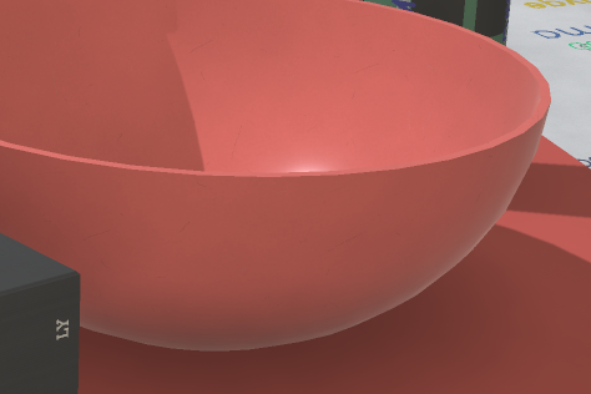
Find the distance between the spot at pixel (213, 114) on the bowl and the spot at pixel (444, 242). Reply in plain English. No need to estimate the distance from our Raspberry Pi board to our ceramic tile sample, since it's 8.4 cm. I'd say 15.9 cm.
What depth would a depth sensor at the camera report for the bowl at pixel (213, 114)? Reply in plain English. The depth is 65.2 cm.
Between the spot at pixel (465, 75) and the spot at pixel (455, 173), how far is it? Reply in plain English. Roughly 12.3 cm in a straight line.
